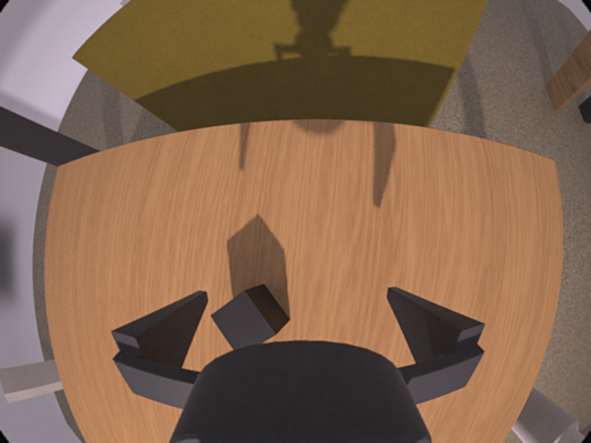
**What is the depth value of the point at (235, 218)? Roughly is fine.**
20 cm

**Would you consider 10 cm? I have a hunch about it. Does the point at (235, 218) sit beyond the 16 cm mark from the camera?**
Yes

